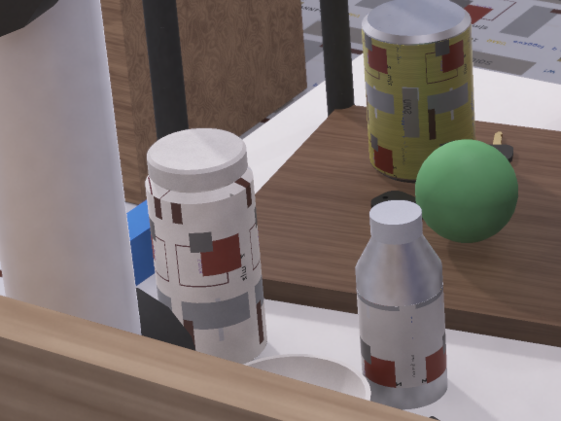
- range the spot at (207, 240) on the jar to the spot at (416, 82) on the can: 25 centimetres
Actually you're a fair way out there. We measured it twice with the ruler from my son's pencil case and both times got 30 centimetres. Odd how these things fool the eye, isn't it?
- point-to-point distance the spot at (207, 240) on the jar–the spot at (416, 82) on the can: 30 centimetres
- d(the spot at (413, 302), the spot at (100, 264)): 43 centimetres
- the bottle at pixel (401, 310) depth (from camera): 162 centimetres
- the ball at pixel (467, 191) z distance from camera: 178 centimetres
